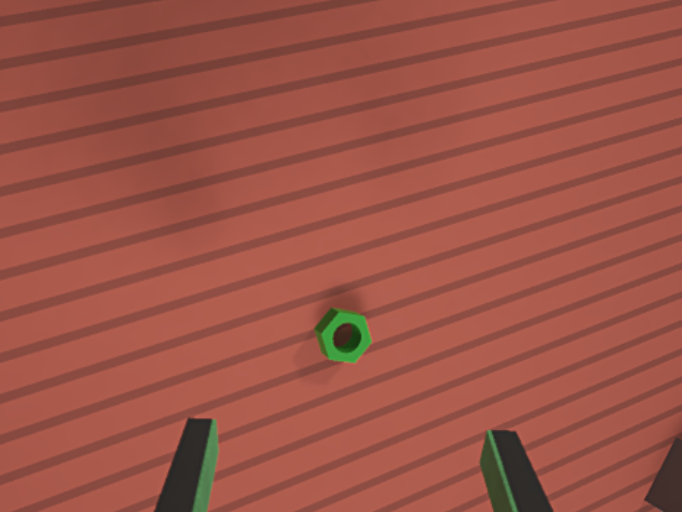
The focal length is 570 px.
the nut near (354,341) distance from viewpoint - 20 cm
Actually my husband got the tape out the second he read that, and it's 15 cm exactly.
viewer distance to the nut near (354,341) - 15 cm
